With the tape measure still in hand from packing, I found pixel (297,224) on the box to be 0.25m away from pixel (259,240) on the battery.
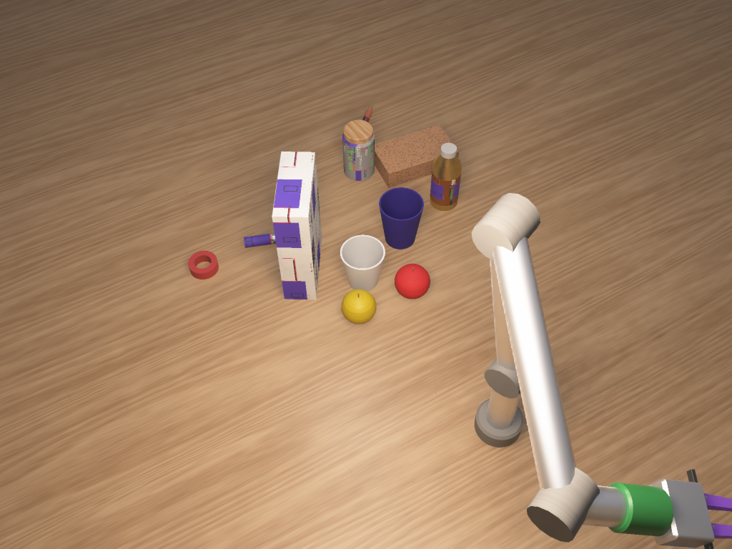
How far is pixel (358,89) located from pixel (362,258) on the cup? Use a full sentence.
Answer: Between pixel (362,258) on the cup and pixel (358,89), the distance is 0.52m.
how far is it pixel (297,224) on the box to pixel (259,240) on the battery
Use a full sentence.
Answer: In the real scene, pixel (297,224) on the box and pixel (259,240) on the battery are separated by 0.25m, point to point.
